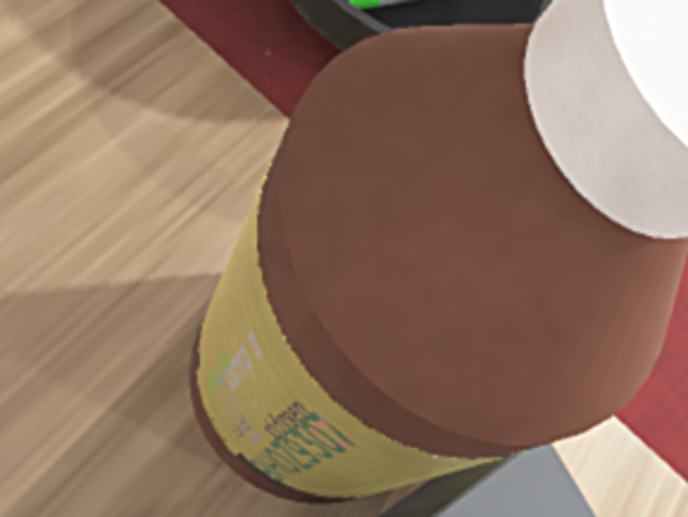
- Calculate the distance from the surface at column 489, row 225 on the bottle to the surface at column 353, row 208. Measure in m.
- Straight-line distance, the surface at column 489, row 225 on the bottle to the surface at column 353, row 208: 0.018m.
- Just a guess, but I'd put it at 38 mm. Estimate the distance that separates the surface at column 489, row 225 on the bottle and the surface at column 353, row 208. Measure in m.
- Measured in 3D, the distance from the surface at column 489, row 225 on the bottle to the surface at column 353, row 208 is 0.018m.
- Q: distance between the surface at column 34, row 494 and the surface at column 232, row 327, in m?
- The straight-line distance between the surface at column 34, row 494 and the surface at column 232, row 327 is 0.071m.
